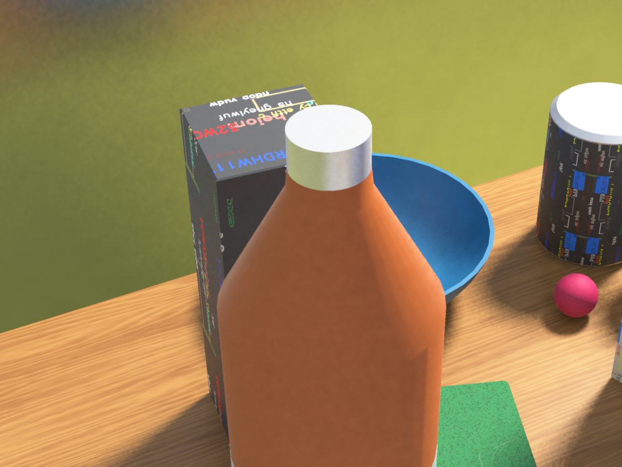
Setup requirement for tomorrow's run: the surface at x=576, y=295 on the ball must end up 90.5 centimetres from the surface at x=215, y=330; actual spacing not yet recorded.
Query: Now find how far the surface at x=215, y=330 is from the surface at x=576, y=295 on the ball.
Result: 25 centimetres
